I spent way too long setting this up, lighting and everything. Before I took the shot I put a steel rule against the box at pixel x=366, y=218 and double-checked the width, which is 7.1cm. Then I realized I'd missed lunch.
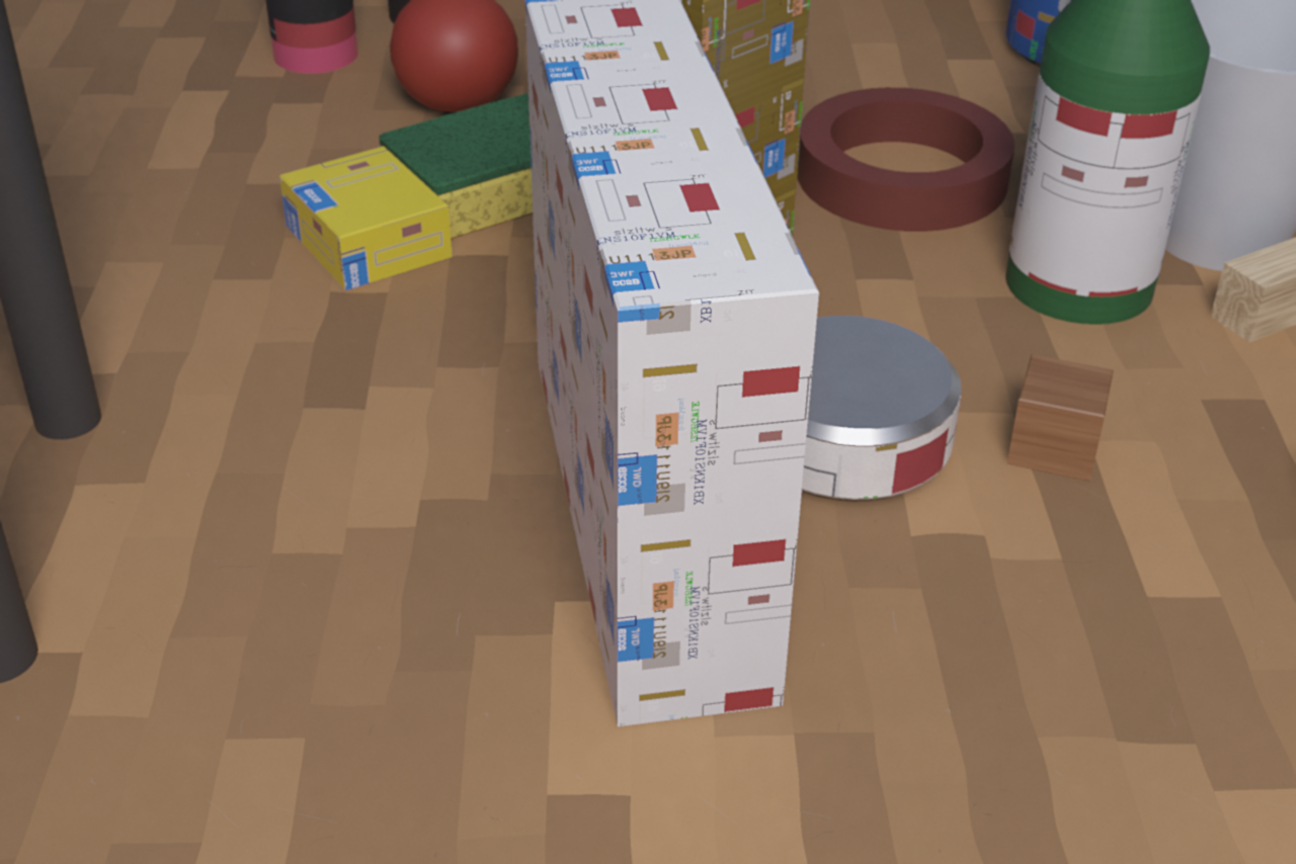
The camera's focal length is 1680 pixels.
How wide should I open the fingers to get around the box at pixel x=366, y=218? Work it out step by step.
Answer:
Actual span: about 7.1 cm, as given
There's nothing to calculate: the width is 7.1 cm.
